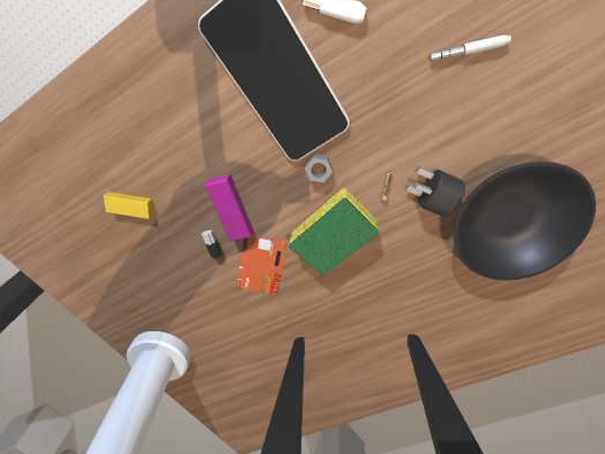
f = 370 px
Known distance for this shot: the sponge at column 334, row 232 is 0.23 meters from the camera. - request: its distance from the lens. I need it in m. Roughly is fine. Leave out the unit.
0.23
